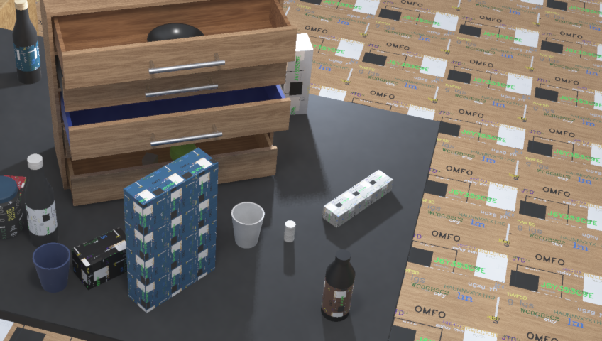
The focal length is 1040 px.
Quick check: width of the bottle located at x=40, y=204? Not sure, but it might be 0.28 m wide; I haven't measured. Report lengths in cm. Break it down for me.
Distance ≈ 217.2 cm
Edge pixels: (25, 202), (54, 198)
Apparent size = sqrt((54 - 25)^2 + (202 - 198)^2) = 29 px
Real size = distance * apparent size / focal length = 217.2 * 29 / 1040 = 6.1 cm
